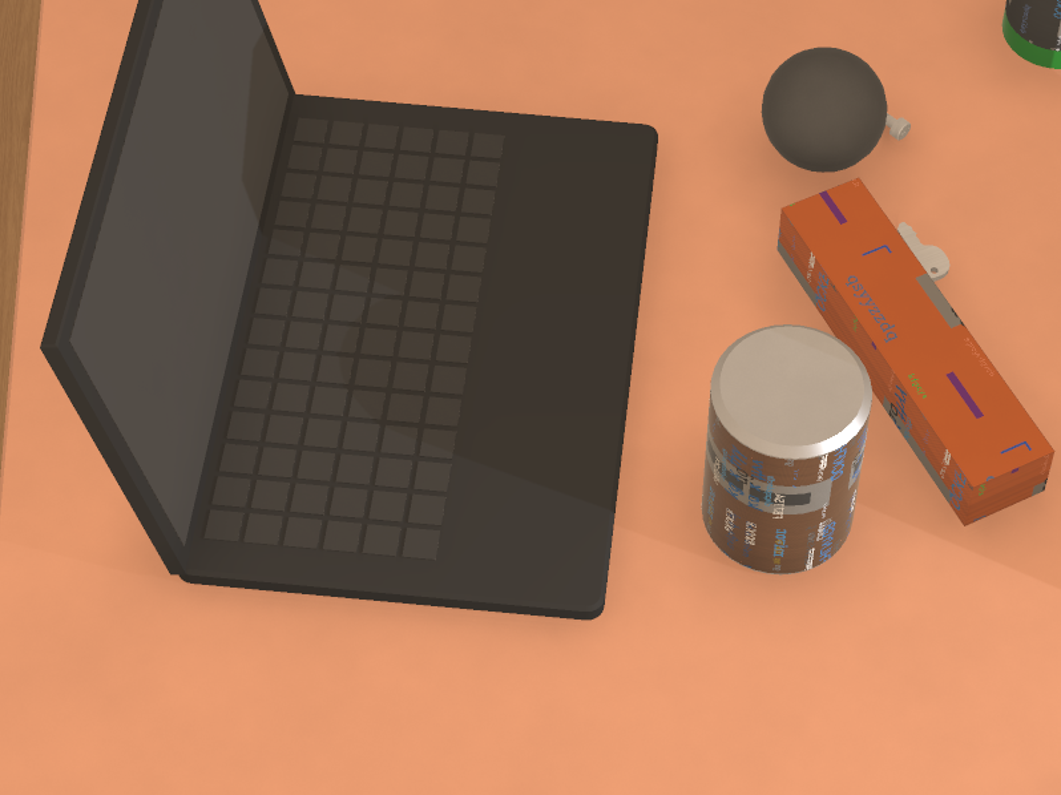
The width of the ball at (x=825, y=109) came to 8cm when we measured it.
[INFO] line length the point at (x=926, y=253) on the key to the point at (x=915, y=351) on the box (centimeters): 12
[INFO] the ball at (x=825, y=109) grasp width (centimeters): 8
